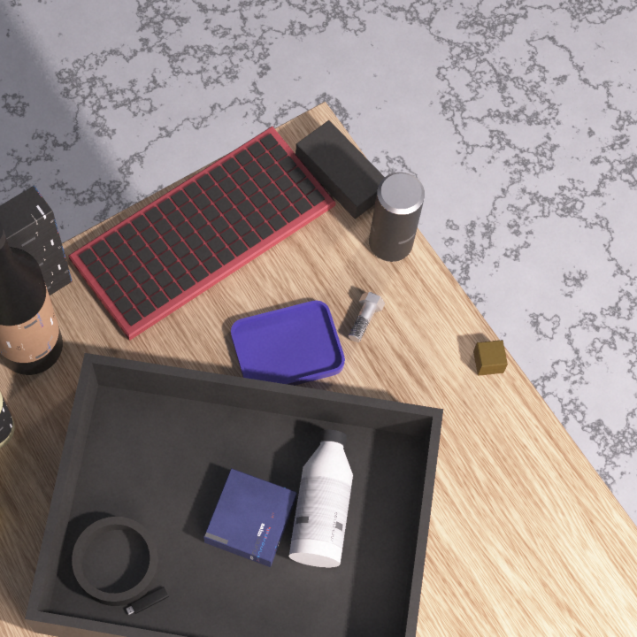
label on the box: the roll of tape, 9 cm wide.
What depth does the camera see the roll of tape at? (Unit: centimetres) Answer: 157
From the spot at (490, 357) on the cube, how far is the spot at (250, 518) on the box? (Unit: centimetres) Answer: 32
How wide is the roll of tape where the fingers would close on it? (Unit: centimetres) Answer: 9
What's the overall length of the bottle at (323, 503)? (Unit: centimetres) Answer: 15
